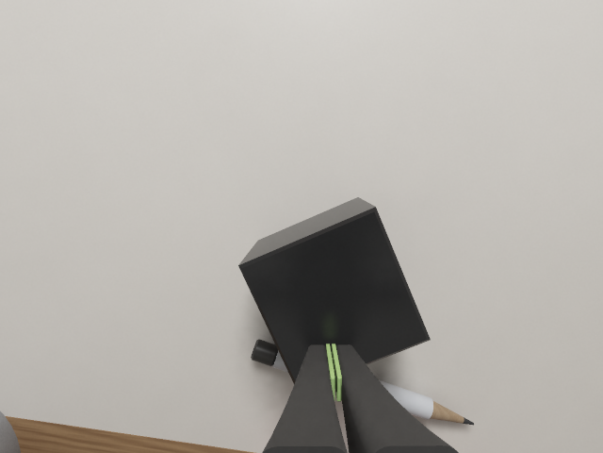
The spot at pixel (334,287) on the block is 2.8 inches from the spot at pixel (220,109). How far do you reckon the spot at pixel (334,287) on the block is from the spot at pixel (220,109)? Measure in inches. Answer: 2.8 inches
